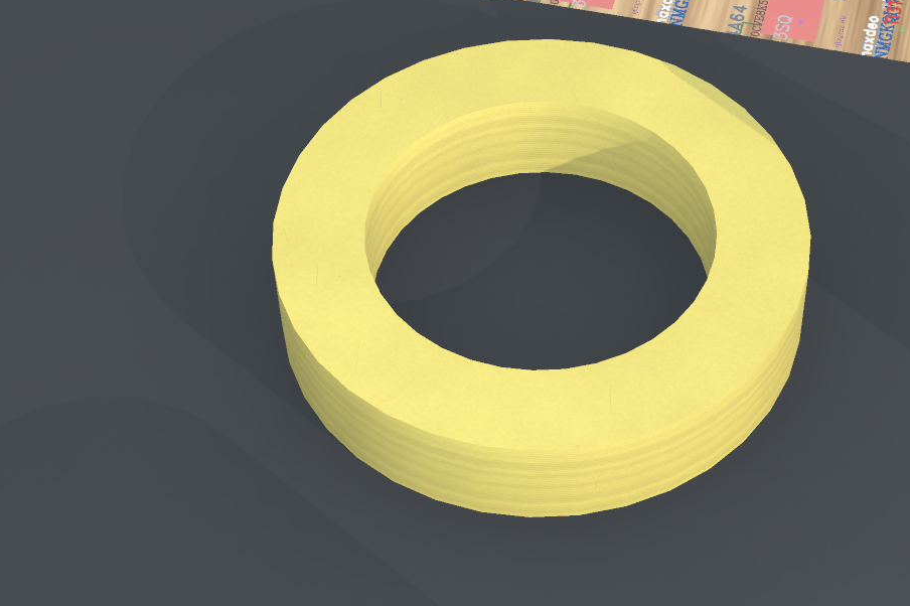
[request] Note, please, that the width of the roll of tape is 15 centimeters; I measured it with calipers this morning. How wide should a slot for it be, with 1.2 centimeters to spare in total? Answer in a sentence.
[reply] It works out to 16.2 centimeters.
